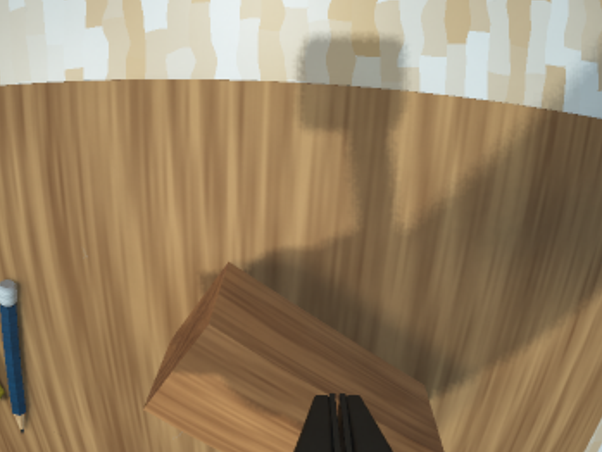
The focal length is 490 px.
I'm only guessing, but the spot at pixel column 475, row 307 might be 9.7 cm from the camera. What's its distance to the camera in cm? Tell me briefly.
19.9 cm from the camera.
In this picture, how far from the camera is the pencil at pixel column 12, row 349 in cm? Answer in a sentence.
The depth is 20.2 cm.
